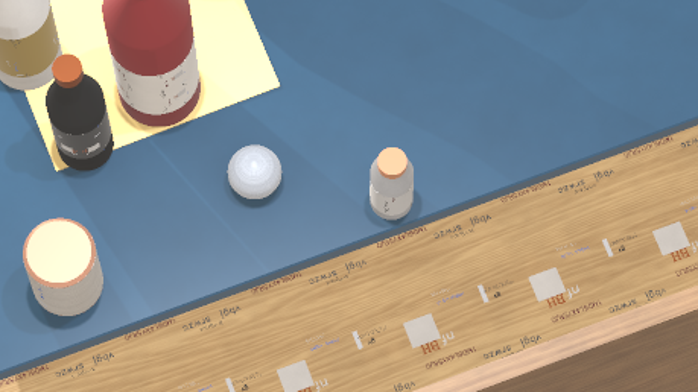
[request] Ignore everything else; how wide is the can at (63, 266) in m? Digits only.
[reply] 0.07
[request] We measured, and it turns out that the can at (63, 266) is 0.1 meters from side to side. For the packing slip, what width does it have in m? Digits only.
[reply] 0.1
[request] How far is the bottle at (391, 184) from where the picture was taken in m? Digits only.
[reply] 4.63
